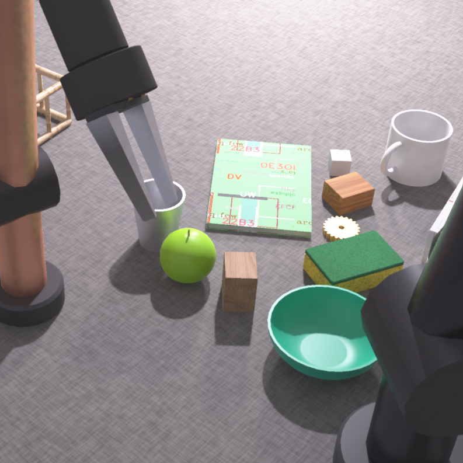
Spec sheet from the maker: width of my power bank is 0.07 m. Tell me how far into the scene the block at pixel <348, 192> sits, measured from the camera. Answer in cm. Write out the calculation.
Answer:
True span ≈ 6.8 cm
Edges: (324, 200), (371, 186)
Span in pixels = √((371 - 324)² + (200 - 186)²) = 49 px
Focal length ≈ 900 px
Depth = focal length · true span / span in pixels = 900 · 6.8 / 49 = 124.9 cm
